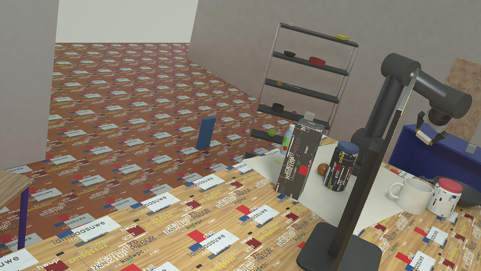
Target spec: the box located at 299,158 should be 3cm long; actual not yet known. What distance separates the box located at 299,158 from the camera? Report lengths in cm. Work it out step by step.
Physical size: about 21.9 cm
Opposite edges: (286, 195), (311, 121)
Size in the image = sqrt((311 - 286)^2 + (195 - 121)^2) = 78 px
Focal length: about 430 px
Depth = focal length * physical size / size in the image = 430 * 21.9 / 78 = 120.7 cm
